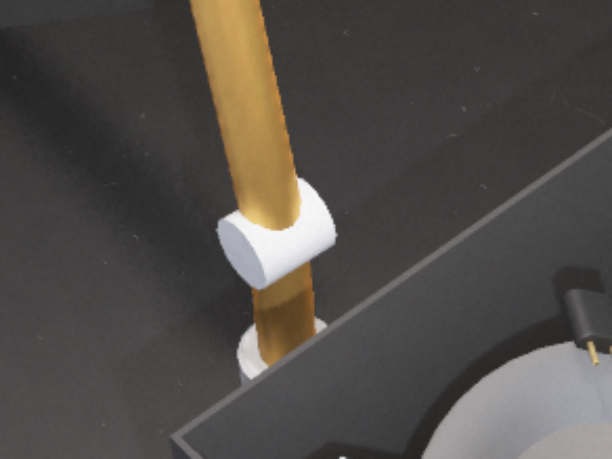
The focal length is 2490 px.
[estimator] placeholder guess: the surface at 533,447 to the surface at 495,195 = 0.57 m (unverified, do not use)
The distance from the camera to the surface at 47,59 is 2.12 m.
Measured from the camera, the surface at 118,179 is 2.03 m away.
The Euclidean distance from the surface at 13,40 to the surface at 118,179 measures 0.19 m.
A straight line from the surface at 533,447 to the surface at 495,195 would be 0.33 m long.
